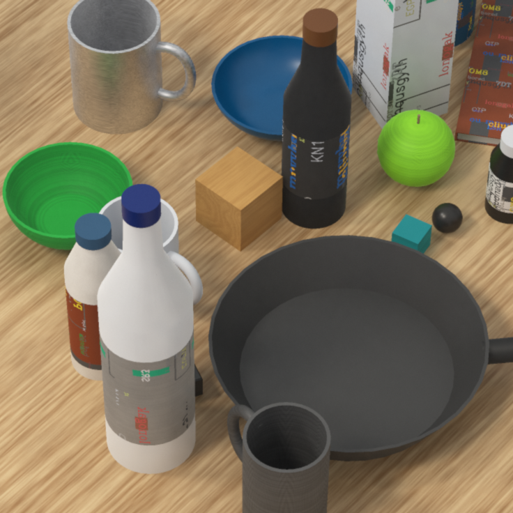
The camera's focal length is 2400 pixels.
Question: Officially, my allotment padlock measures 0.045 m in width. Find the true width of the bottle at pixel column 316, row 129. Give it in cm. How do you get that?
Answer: Depth ≈ 210.3 cm
Edge pixels: (283, 117), (350, 119)
Apparent span = √((350 - 283)² + (119 - 117)²) = 67 px
Real span = depth · apparent span / focal length = 210.3 · 67 / 2400 = 5.9 cm
